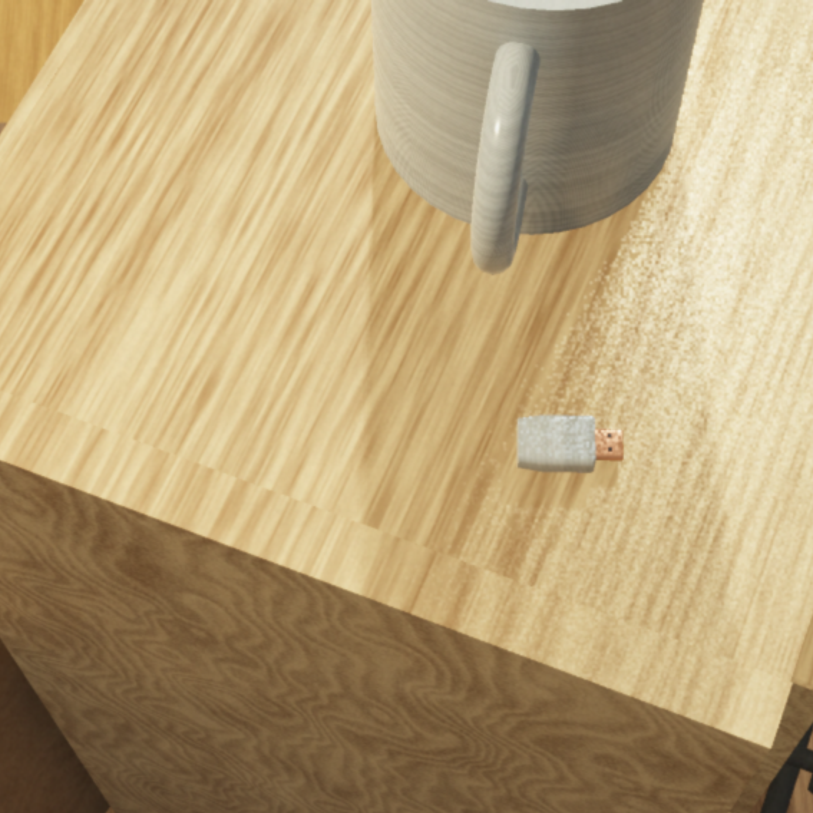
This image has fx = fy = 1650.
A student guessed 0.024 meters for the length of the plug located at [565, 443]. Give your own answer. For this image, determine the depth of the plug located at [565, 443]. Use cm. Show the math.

Real size ≈ 2.5 cm
Endpoints: (518, 443), (623, 443)
Size in the image = 623 - 518 = 105 px
Distance from the camera = focal length * real size / size in the image = 1650 * 2.5 / 105 = 39.3 cm
